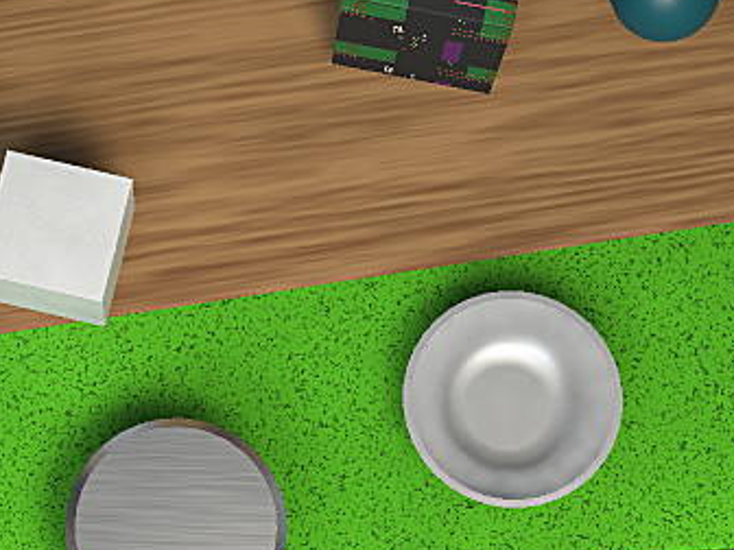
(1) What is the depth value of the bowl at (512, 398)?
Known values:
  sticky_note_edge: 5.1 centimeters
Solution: about 119.8 centimeters
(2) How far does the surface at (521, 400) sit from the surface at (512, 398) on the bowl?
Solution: about 0.4 centimeters
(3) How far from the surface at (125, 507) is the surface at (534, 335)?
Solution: about 17.7 centimeters
